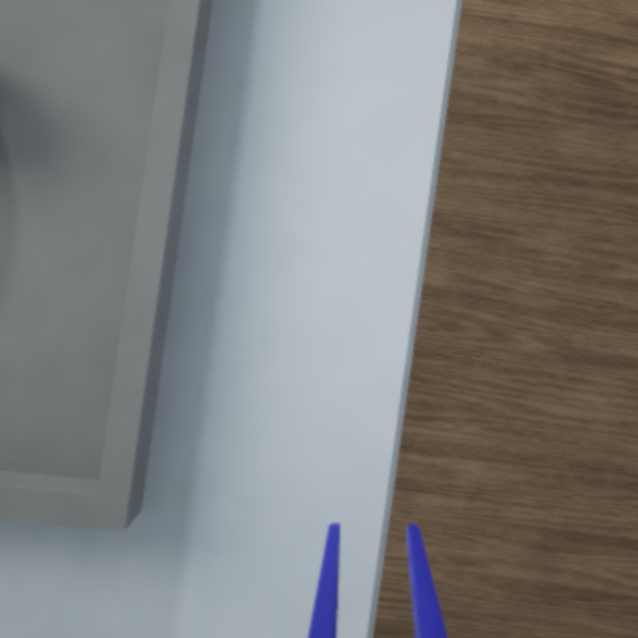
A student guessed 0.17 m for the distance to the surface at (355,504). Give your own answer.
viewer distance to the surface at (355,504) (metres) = 0.18
